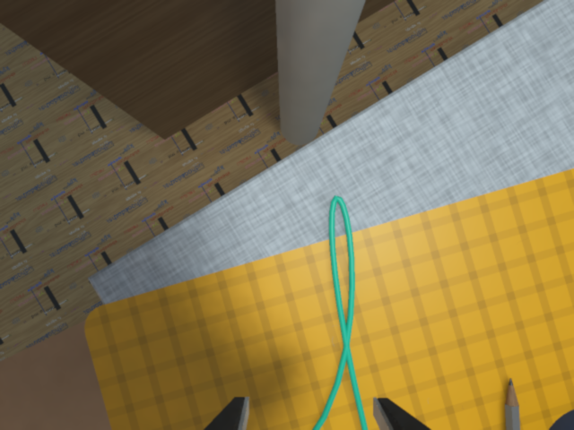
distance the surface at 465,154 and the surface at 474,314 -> Roughly 102 mm.
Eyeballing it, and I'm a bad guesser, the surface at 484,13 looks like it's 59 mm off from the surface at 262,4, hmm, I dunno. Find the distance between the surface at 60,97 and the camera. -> The camera is 1004 mm from the surface at 60,97.
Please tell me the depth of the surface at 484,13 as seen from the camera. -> Approximately 1015 mm.
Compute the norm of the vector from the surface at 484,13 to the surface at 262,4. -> Roughly 626 mm in a straight line.
